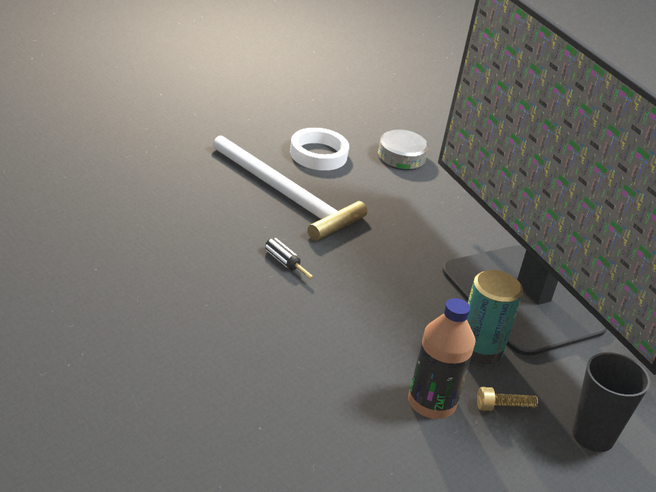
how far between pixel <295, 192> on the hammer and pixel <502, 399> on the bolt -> 1.7 ft
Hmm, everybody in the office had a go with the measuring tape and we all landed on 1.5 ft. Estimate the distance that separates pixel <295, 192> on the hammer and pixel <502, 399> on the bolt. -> 1.5 ft
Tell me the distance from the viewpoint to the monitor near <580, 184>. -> 4.3 ft
